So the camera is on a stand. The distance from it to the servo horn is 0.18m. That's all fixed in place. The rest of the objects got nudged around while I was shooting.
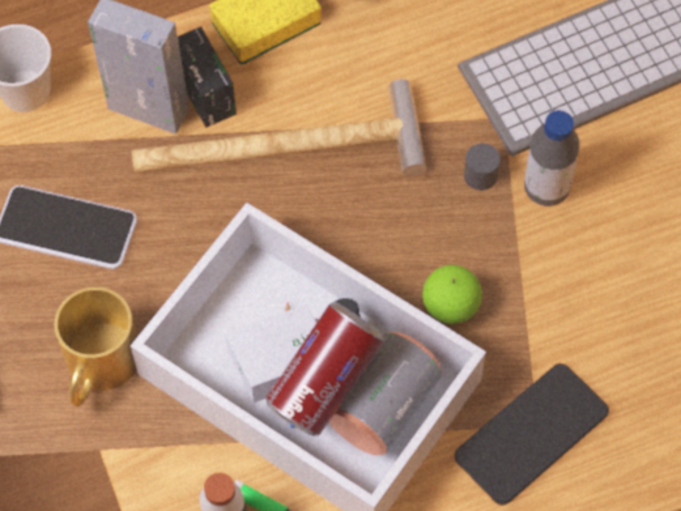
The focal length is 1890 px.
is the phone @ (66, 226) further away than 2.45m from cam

No

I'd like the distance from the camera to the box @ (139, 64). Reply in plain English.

The depth at the box @ (139, 64) is 2m.

